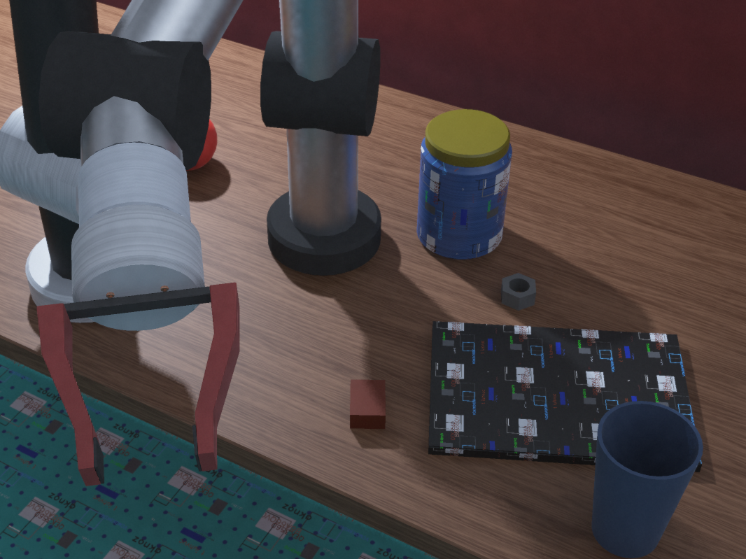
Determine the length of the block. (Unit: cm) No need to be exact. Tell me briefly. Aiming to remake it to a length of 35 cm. Looks like 5 cm.
